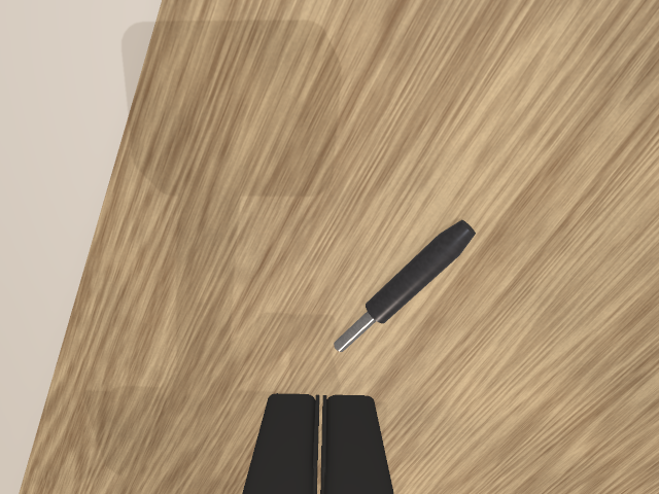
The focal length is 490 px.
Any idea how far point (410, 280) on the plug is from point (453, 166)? 3.3 cm.
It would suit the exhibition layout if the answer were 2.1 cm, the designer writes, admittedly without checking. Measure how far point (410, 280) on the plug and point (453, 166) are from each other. 3.3 cm.
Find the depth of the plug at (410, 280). 13.5 cm.
